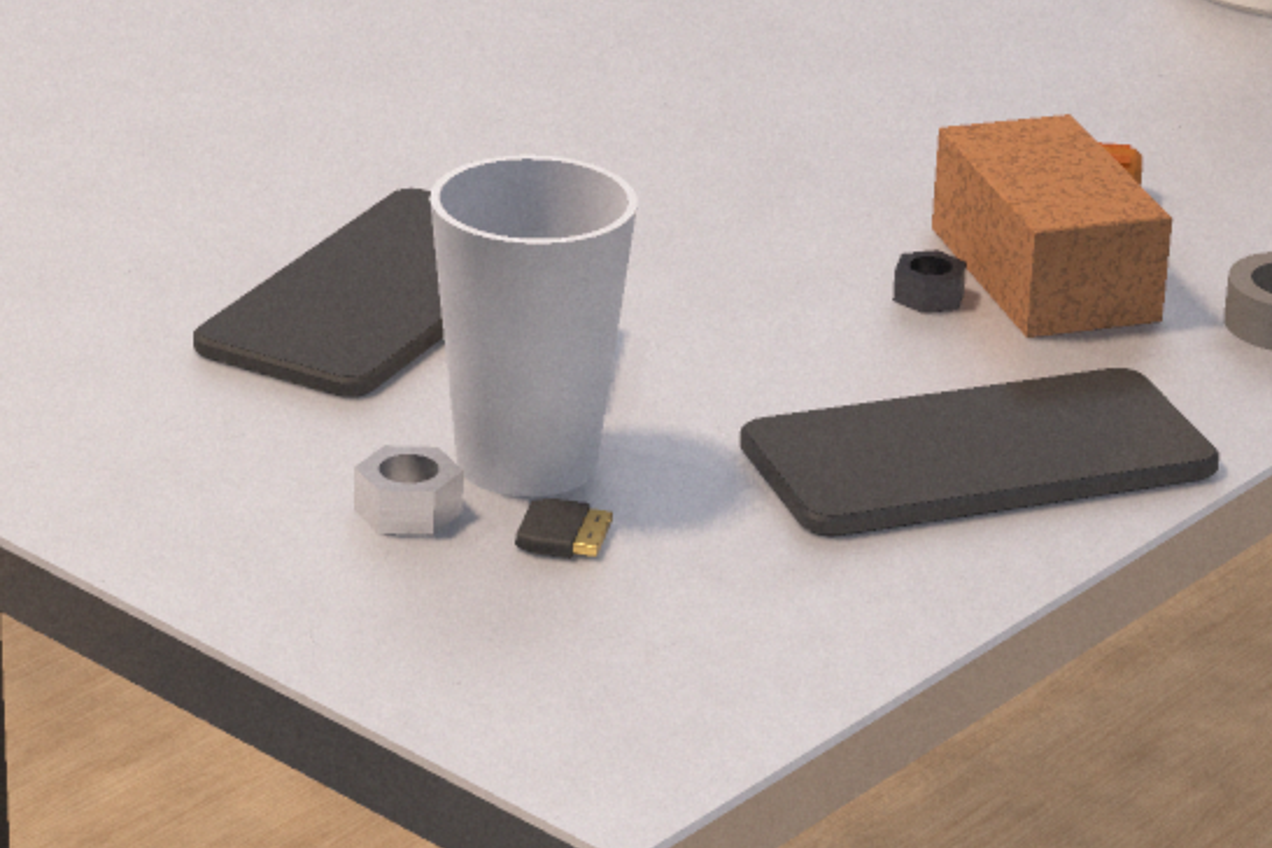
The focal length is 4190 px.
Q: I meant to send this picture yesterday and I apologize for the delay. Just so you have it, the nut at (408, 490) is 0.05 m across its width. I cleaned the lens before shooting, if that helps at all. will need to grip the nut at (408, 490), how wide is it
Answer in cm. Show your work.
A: Physical size ≈ 5.0 cm (from the question)
Answer: 5.0 cm
